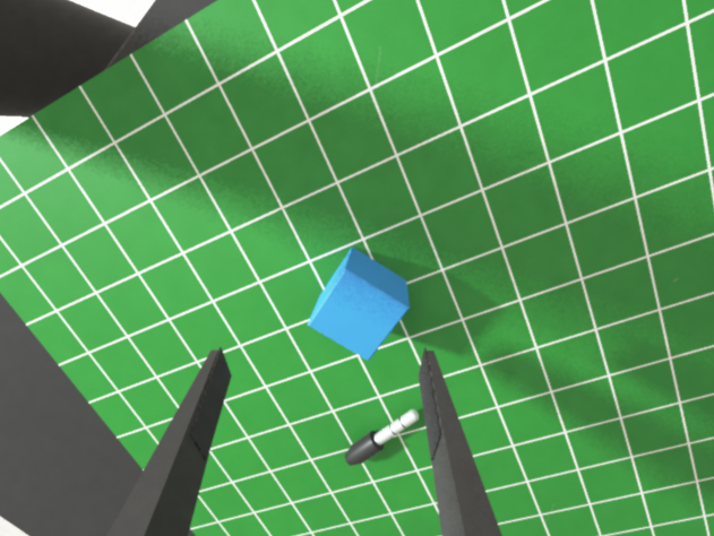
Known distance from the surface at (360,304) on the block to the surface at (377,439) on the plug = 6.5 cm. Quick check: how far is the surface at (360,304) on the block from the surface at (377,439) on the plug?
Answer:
6.5 cm
